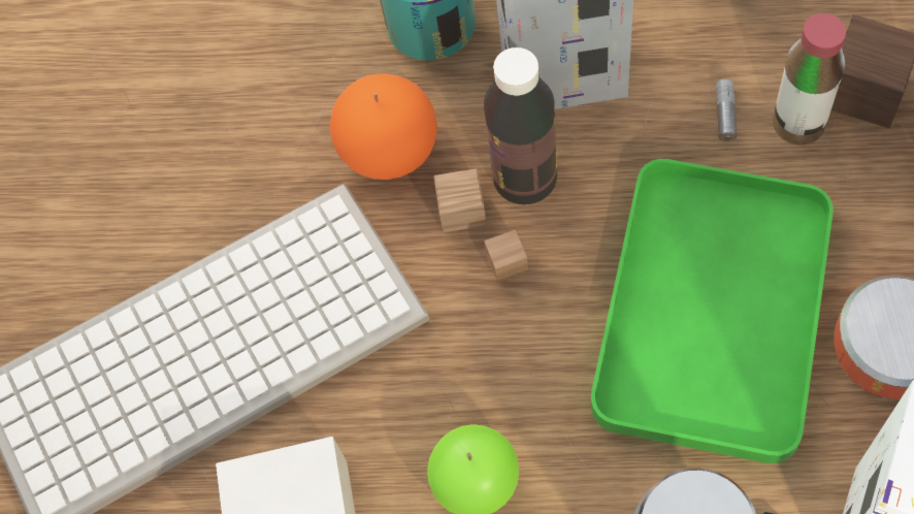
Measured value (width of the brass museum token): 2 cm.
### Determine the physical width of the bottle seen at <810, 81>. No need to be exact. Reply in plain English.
Something like 4 cm.

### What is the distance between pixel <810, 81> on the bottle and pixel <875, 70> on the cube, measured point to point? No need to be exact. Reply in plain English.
My estimate is 7 cm.

